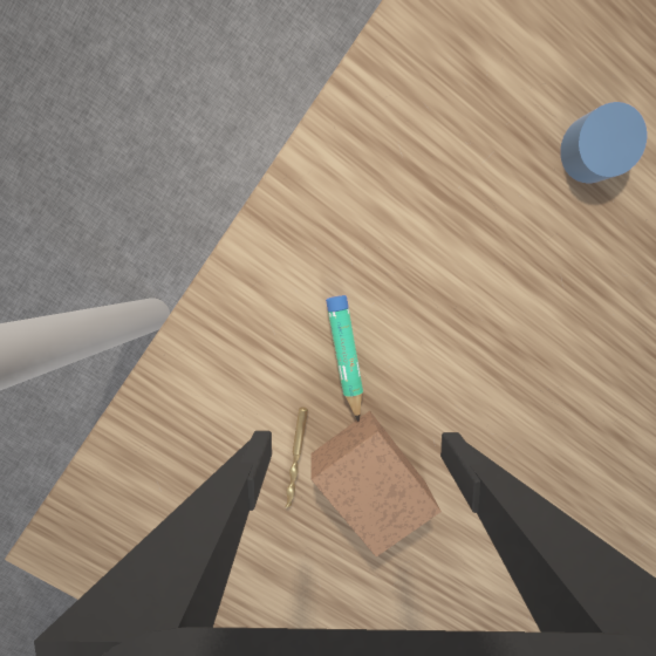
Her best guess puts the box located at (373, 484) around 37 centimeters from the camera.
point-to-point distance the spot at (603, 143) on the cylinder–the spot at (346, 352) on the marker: 26 centimeters
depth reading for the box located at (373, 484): 30 centimeters
